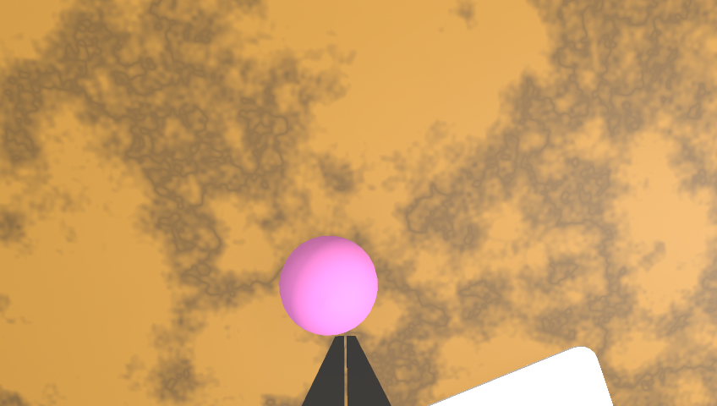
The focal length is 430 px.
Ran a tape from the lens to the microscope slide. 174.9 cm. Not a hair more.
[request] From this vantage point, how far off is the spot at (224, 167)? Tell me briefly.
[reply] That's 19.8 cm.
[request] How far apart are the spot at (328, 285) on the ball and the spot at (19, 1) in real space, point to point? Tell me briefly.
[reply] Close to 17.9 cm.
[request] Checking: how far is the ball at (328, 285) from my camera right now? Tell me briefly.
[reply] It's roughly 16.6 cm from the lens.
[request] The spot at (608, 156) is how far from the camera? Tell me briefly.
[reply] Somewhere near 20.7 cm.
